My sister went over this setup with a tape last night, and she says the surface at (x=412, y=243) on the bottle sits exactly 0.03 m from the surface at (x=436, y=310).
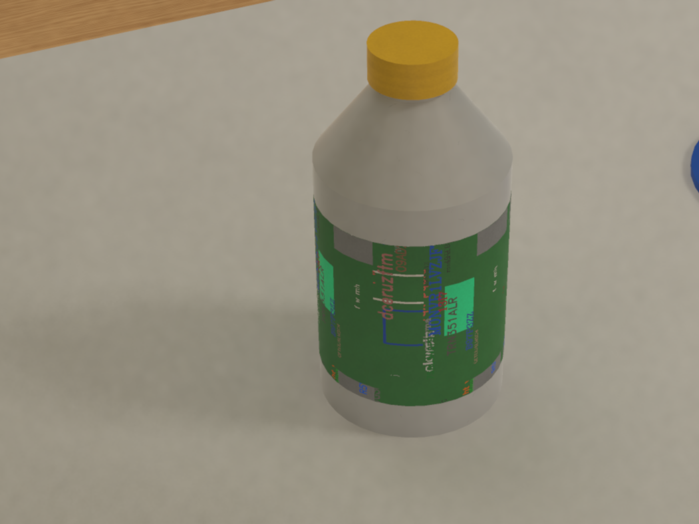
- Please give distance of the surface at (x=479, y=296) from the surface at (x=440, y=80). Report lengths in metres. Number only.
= 0.08
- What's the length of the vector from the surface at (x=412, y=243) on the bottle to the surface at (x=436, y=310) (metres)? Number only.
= 0.03
